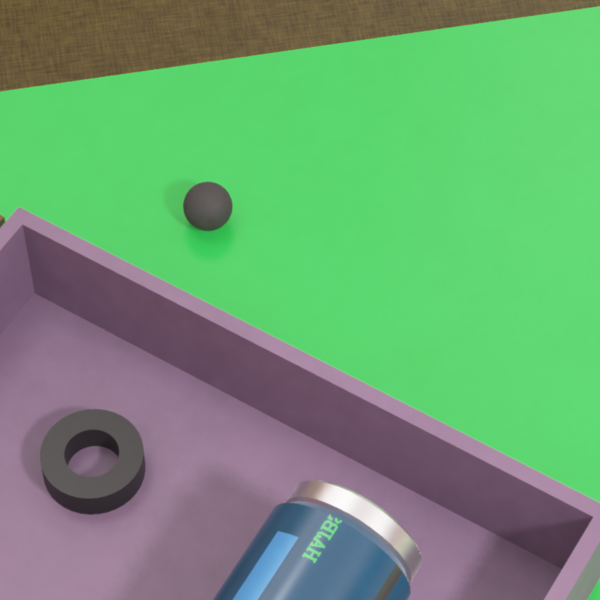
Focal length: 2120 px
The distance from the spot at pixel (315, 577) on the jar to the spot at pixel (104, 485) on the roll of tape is 180 mm.
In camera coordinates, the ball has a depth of 1329 mm.
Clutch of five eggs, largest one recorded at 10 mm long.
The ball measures 31 mm across.
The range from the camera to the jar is 1090 mm.
